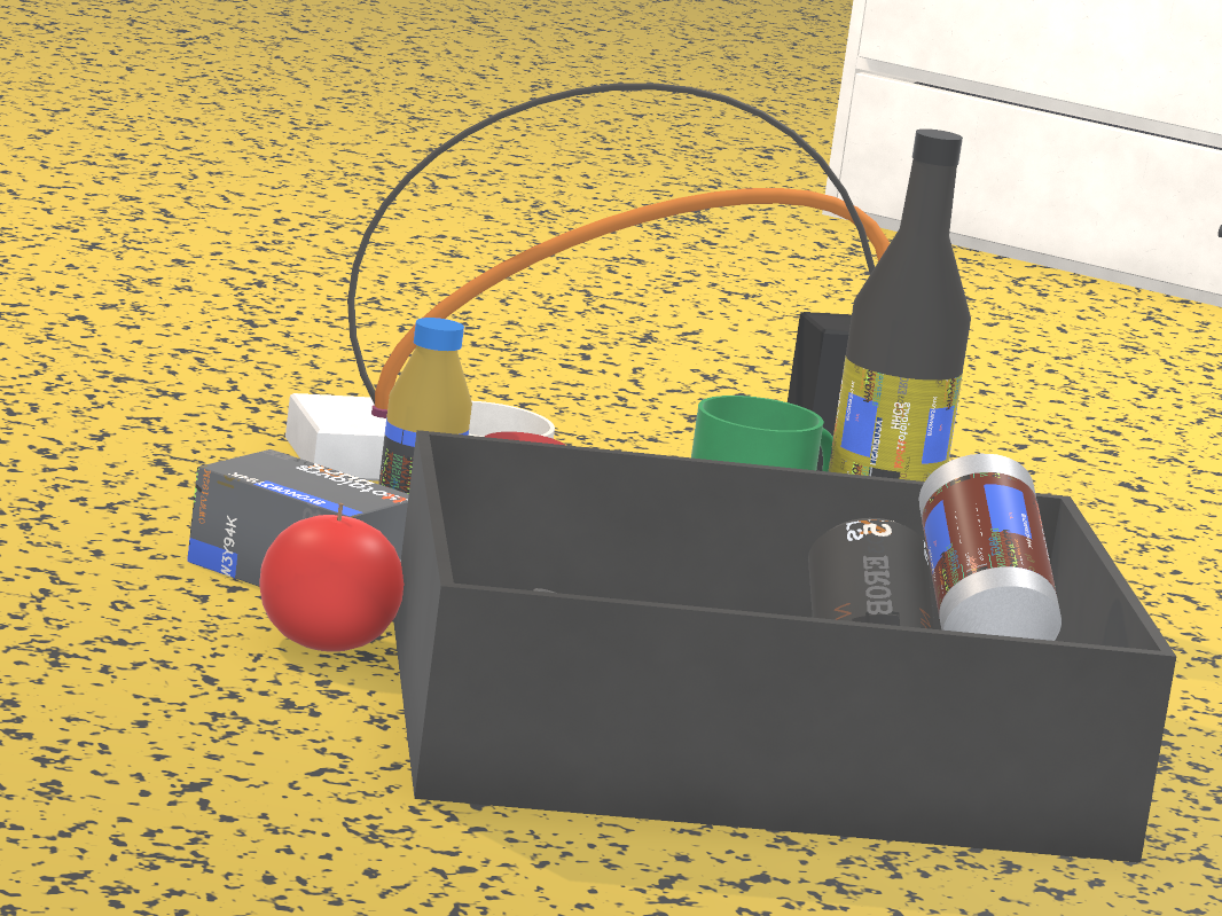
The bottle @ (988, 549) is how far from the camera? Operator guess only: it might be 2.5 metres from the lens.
2.32 metres
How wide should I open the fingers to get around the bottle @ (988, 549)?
0.06 metres
